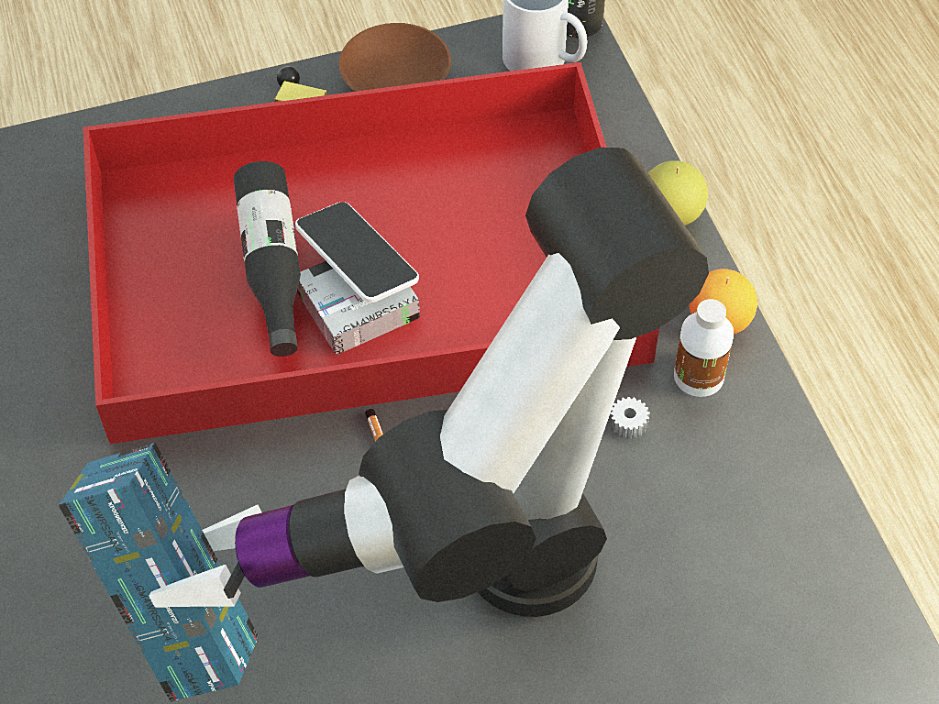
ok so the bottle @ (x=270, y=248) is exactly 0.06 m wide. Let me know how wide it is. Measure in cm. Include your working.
Physical size ≈ 6.0 cm, as given
So the width is 6.0 cm.
